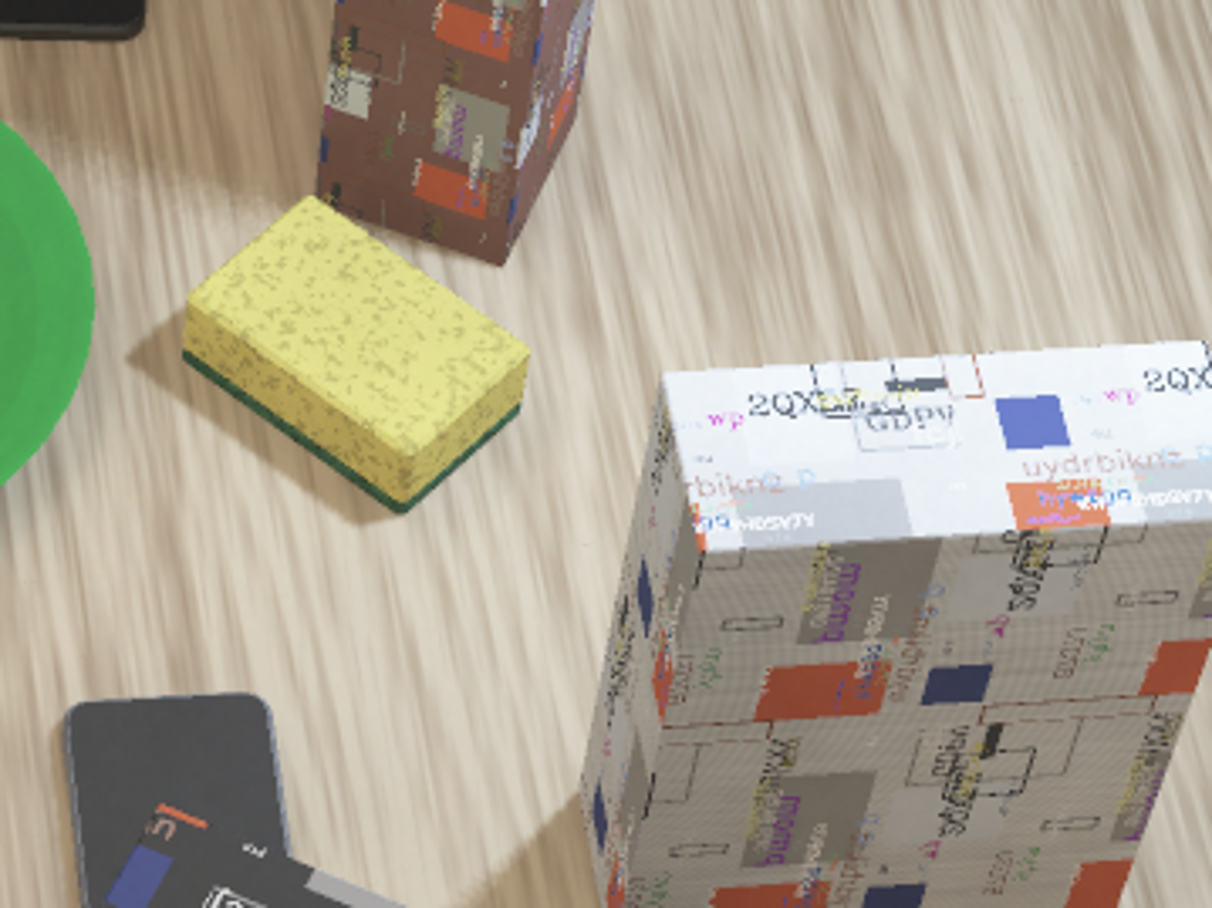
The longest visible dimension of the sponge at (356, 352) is 0.11 meters.
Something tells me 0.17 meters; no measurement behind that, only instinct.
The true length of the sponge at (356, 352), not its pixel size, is 0.11 meters.
